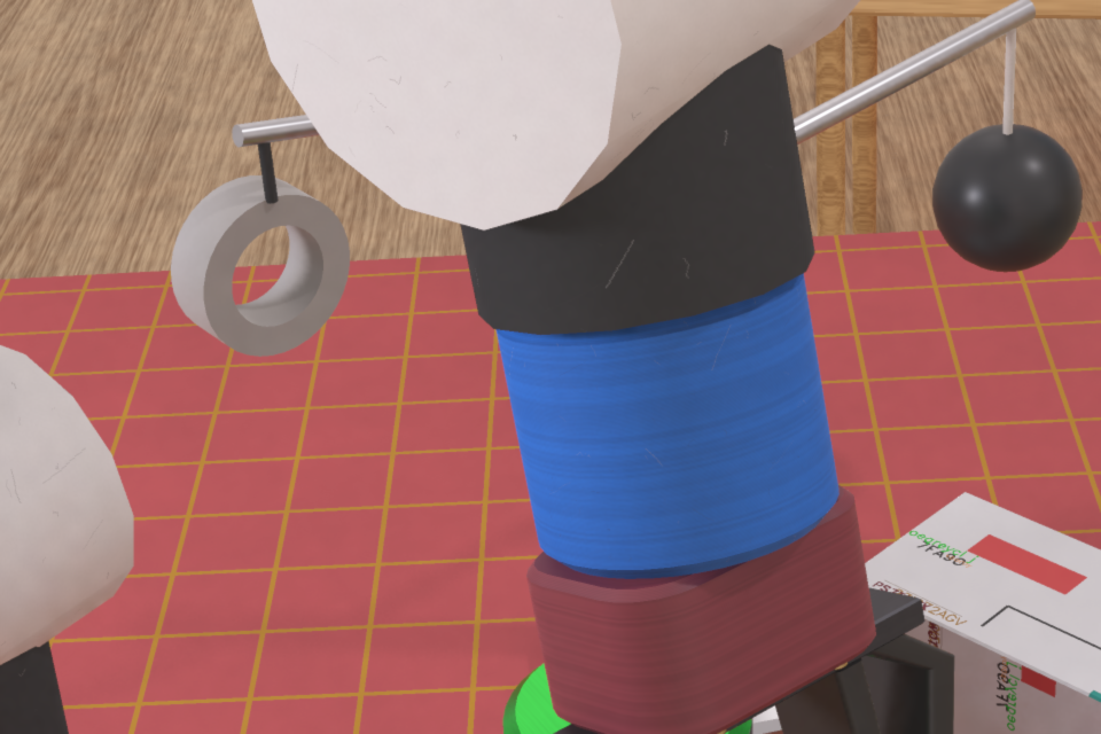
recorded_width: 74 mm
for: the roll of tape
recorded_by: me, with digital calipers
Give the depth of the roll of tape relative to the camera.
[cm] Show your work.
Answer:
Real size = 7.4 cm (as stated)
Opposite edges: (188, 216), (332, 312)
Apparent size = sqrt((332 - 188)**2 + (312 - 216)**2) = 173 px
Focal length ~ 2320 px
Distance = focal length * real size / apparent size = 2320 * 7.4 / 173 = 99.2 cm
